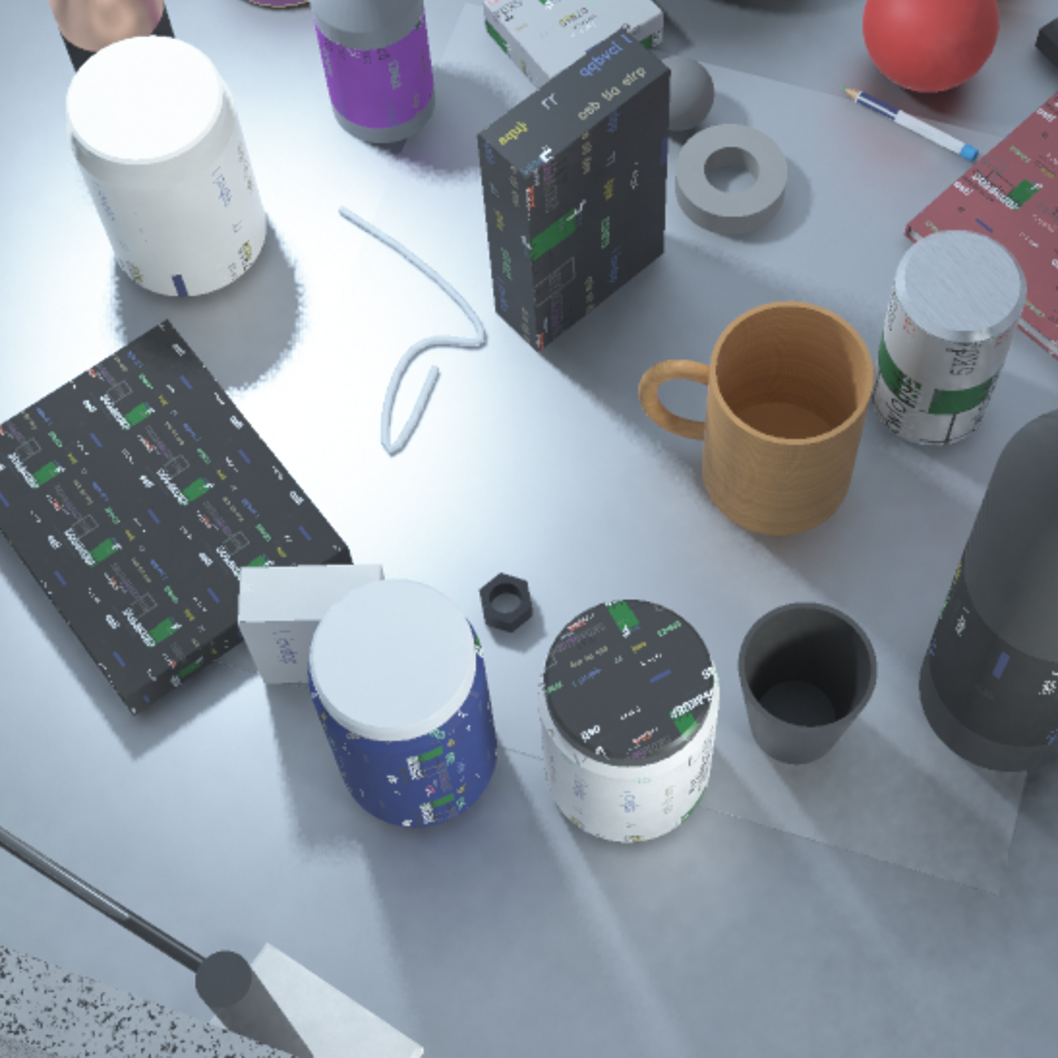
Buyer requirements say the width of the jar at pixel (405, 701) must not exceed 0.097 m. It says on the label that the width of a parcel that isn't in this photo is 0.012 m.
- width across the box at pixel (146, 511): 0.136 m
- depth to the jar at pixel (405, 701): 0.917 m
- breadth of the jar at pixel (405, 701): 0.076 m
